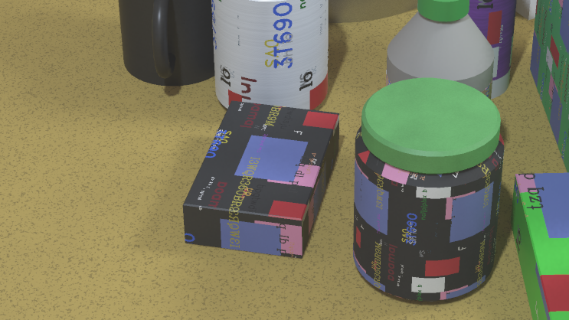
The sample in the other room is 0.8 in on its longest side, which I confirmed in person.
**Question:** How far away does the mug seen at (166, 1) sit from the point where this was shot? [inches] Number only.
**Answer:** 37.5

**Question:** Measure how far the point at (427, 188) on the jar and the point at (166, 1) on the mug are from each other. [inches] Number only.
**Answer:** 10.5

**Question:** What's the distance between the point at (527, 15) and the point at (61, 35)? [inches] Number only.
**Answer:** 13.6

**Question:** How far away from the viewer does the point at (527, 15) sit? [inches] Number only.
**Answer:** 42.5

